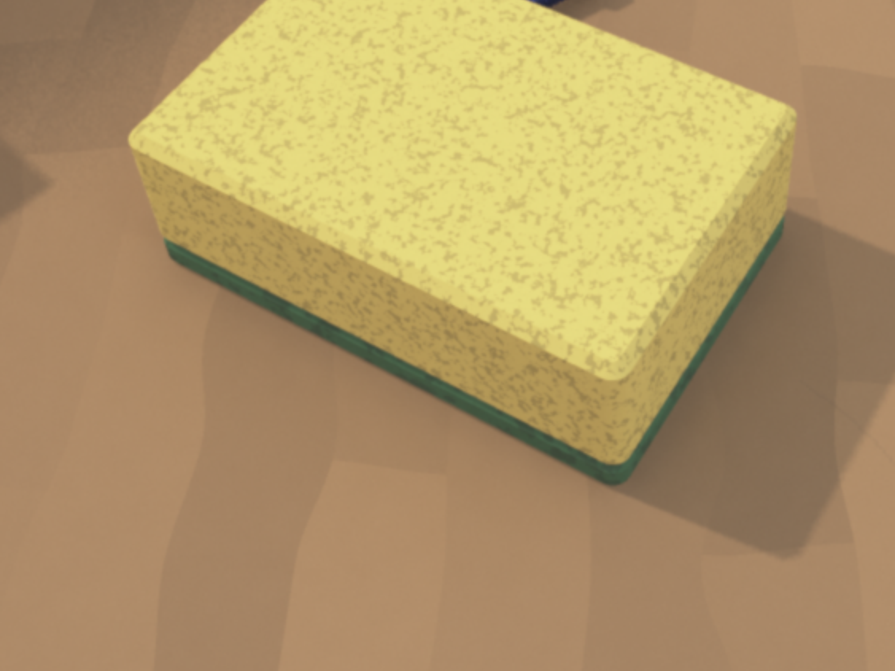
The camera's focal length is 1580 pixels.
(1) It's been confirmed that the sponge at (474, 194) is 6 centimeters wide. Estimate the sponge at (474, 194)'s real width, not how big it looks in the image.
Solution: 6 centimeters
